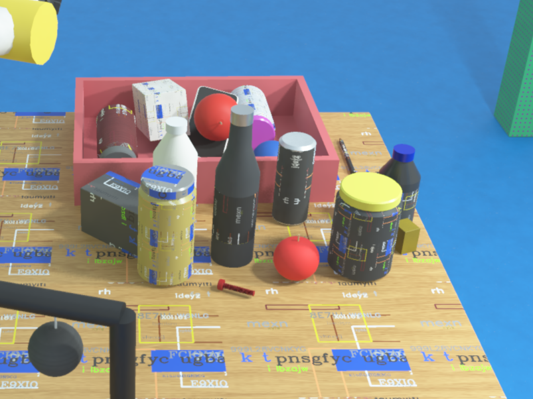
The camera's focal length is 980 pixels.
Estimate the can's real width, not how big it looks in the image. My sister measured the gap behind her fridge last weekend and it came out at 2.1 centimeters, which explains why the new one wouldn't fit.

5 centimeters

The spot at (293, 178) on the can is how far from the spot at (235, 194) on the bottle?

14 centimeters

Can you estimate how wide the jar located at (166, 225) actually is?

7 centimeters

